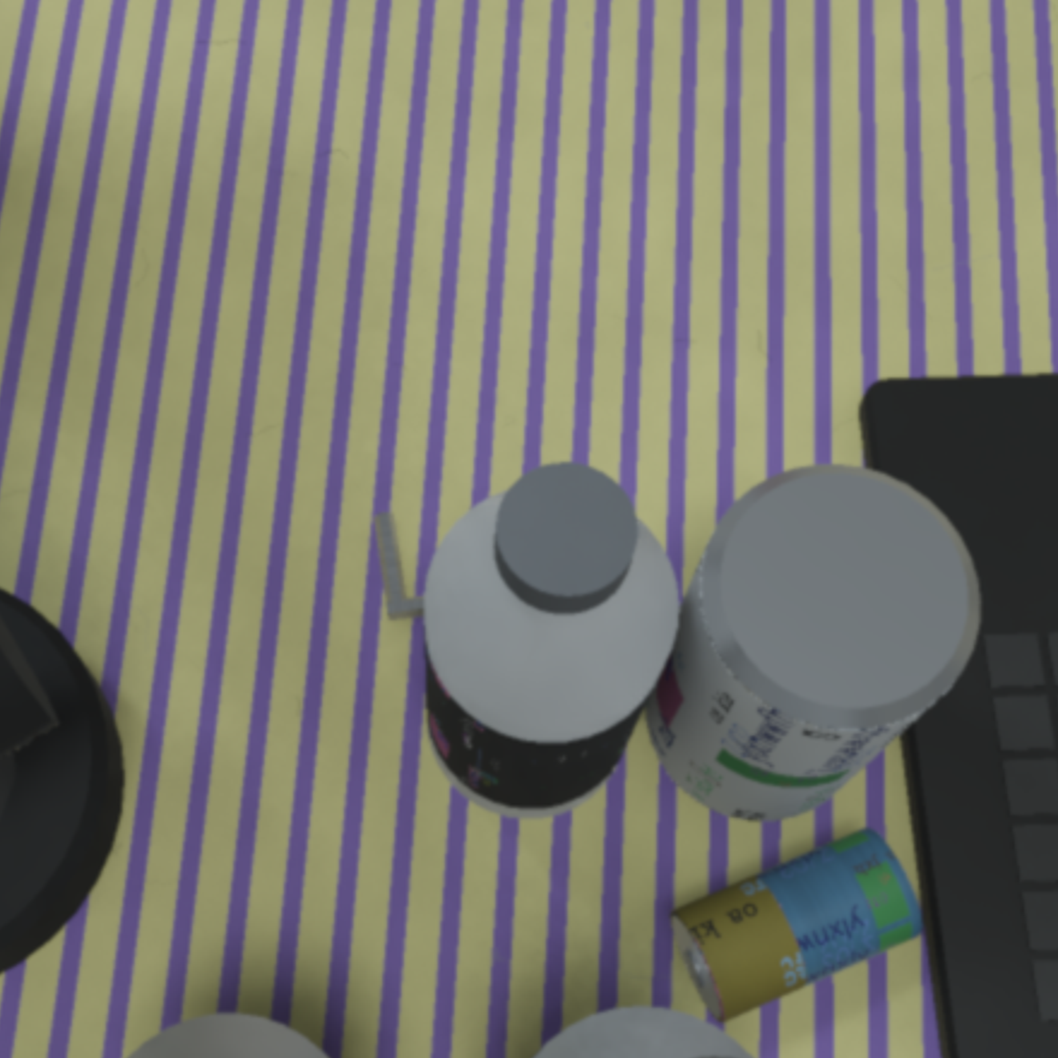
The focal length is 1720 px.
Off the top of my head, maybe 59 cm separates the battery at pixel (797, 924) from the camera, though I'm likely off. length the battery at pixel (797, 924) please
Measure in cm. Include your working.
Depth ≈ 46.9 cm
Edge pixels: (689, 970), (905, 875)
Span in pixels = sqrt((905 - 689)^2 + (970 - 875)^2) = 236 px
Actual span = depth * span in pixels / focal length = 46.9 * 236 / 1720 = 6.4 cm
